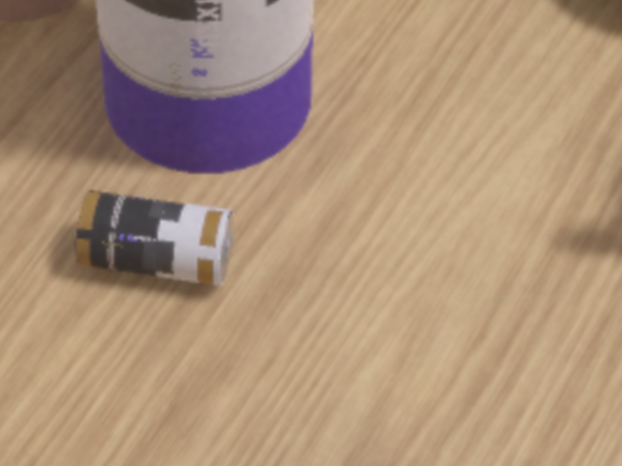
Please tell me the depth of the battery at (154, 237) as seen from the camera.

795mm

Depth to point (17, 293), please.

809mm

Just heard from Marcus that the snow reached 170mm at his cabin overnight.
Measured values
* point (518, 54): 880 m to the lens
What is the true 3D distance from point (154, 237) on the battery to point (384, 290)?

81mm

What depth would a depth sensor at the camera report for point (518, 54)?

880 m can't be right. It looks like about 883mm.

